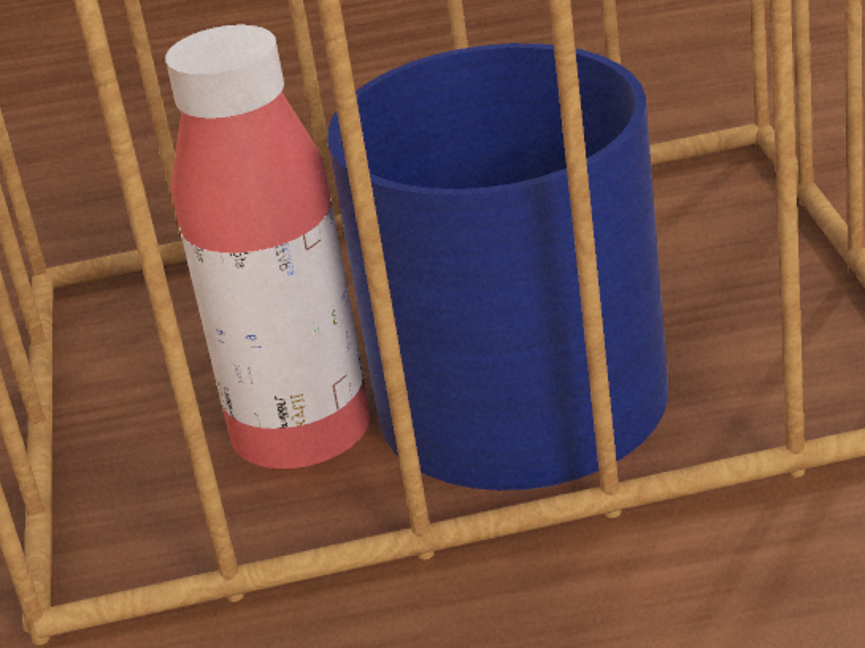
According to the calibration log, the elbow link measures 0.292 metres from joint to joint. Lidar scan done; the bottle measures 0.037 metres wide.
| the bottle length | 0.116 metres. |
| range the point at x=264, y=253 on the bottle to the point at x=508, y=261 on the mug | 0.062 metres. |
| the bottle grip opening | 0.037 metres. |
